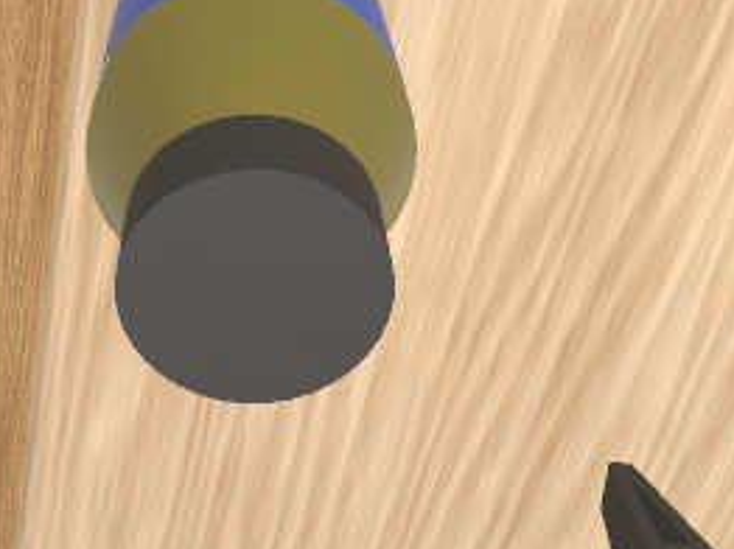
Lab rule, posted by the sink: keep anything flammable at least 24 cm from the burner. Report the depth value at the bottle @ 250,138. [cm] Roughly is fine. 13 cm
